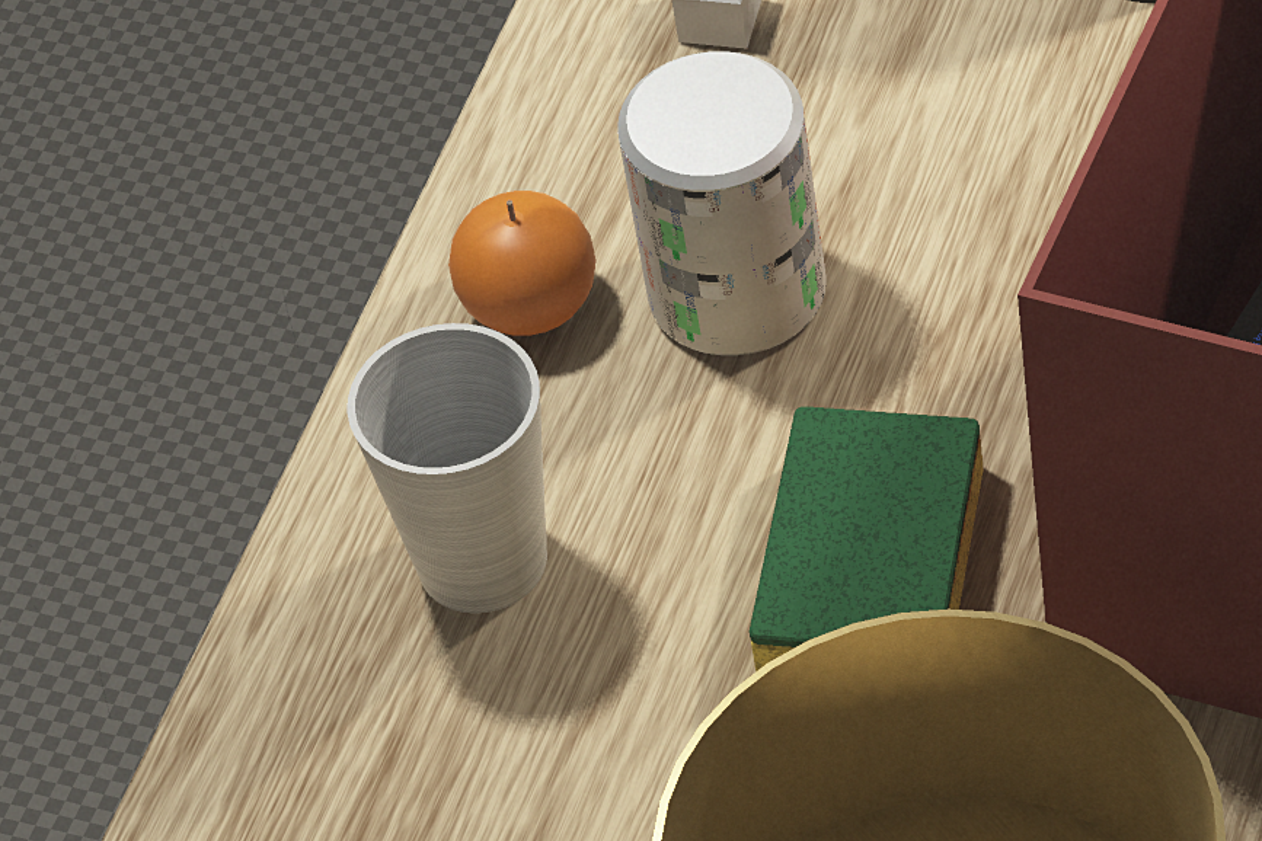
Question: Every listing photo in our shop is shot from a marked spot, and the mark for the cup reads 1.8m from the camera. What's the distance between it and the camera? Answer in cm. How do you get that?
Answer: Depth ≈ 180.0 cm (from the question)
There's nothing to calculate: the depth is 180.0 cm.
